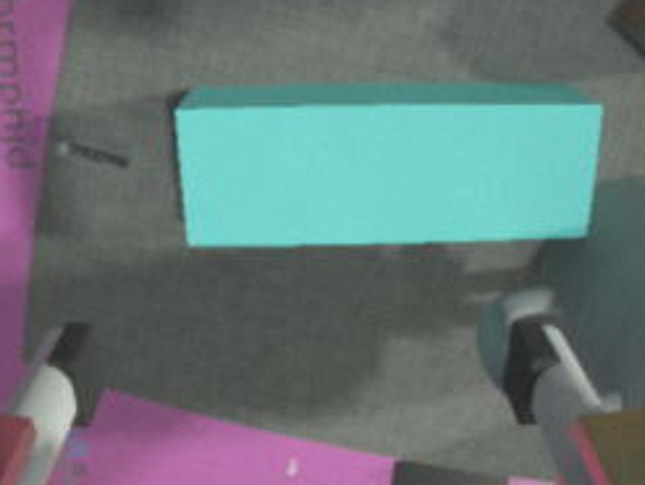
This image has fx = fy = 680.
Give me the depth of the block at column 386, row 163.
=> 205 mm
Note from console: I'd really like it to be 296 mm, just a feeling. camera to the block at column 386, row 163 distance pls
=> 205 mm
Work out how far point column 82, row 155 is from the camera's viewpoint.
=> 230 mm
